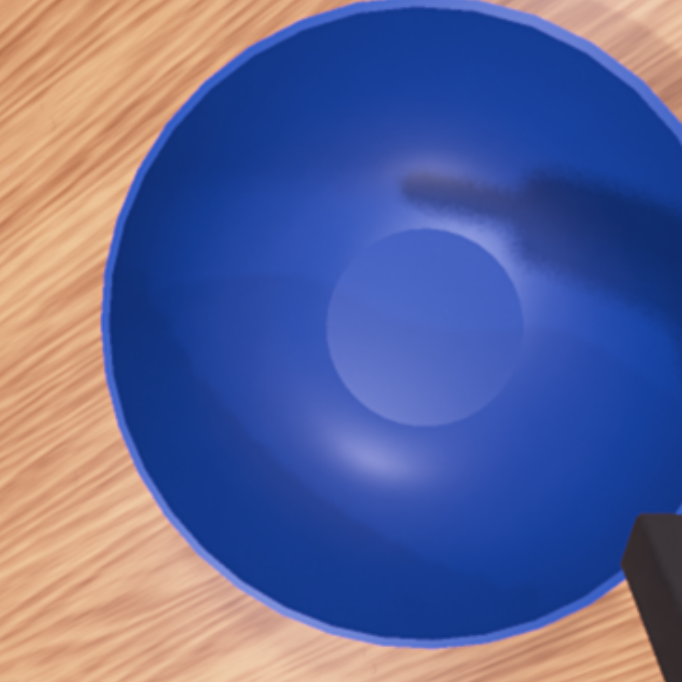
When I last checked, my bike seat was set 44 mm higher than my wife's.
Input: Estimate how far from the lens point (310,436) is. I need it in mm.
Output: 275 mm.
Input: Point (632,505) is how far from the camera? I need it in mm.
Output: Roughly 210 mm from the viewpoint.
